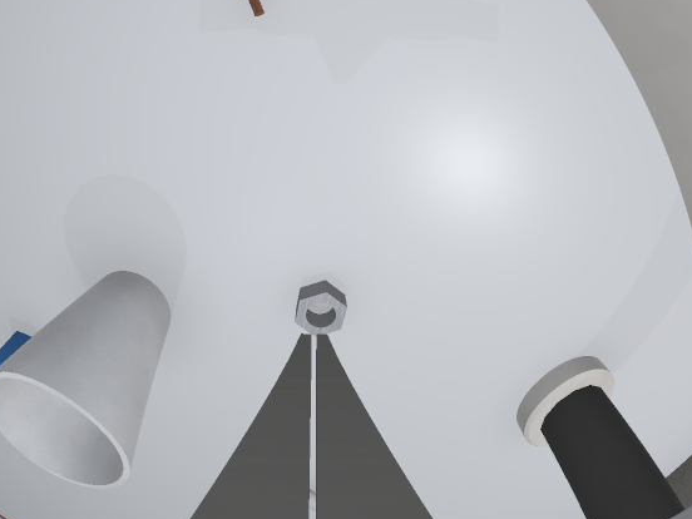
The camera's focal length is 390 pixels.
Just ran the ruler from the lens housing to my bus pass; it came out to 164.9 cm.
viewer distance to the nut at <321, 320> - 21.8 cm
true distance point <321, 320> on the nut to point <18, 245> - 20.1 cm
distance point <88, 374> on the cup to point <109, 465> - 5.7 cm
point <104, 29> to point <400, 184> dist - 17.3 cm
